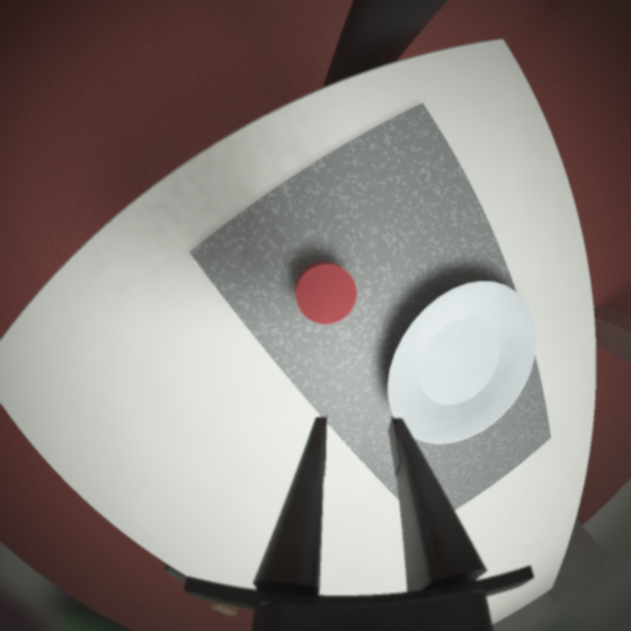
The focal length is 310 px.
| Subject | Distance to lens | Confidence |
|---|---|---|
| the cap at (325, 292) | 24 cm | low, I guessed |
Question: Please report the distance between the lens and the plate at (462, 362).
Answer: 25 cm.

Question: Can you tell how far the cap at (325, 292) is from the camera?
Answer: 20.6 cm.

